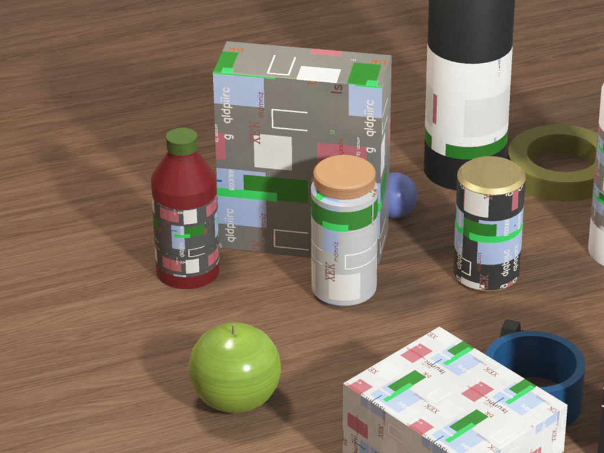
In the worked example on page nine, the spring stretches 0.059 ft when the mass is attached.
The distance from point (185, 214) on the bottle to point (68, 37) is 1.8 ft.
